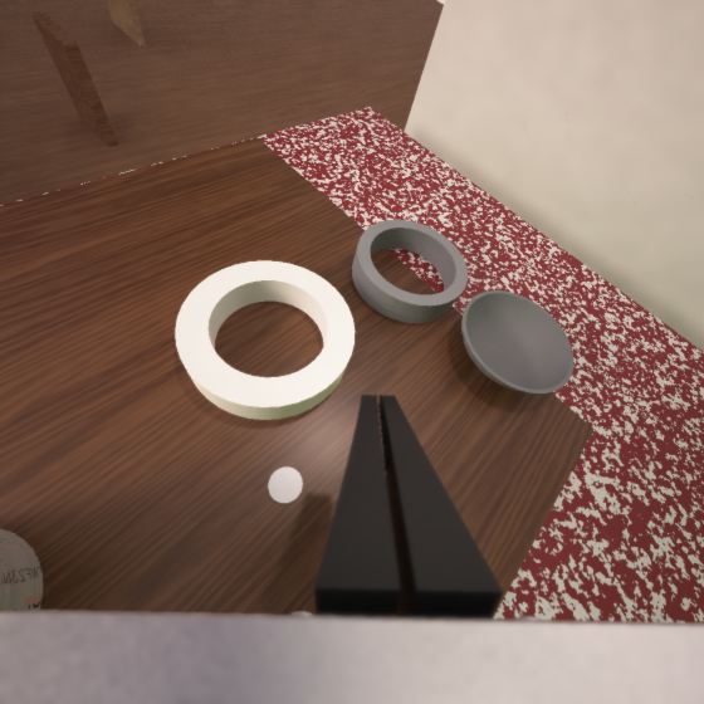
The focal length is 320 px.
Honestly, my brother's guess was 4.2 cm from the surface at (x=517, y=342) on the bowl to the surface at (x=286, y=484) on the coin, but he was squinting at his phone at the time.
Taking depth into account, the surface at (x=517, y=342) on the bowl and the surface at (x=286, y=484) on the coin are 21.7 cm apart.
